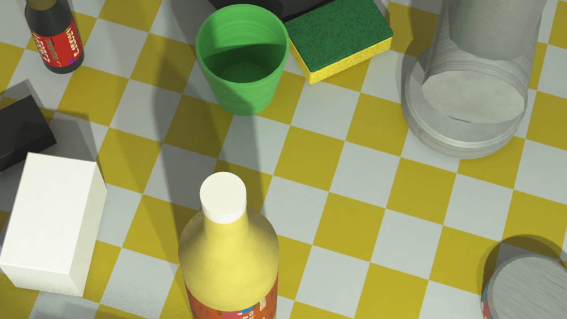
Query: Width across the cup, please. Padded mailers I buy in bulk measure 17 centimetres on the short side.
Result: My estimate is 8.6 centimetres.
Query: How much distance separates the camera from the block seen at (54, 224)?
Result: The block seen at (54, 224) sits about 88.3 centimetres away.
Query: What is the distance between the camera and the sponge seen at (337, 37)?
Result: Roughly 101.2 centimetres.
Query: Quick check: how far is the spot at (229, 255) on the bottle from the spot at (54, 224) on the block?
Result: Around 23.7 centimetres, point to point.
